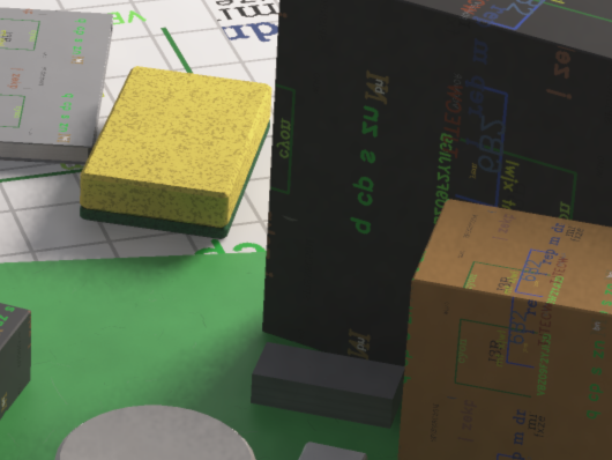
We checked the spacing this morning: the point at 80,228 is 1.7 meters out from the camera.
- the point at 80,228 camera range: 1.7 meters.
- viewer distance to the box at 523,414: 1.4 meters.
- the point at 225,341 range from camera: 1.6 meters.
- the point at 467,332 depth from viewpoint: 1.4 meters.
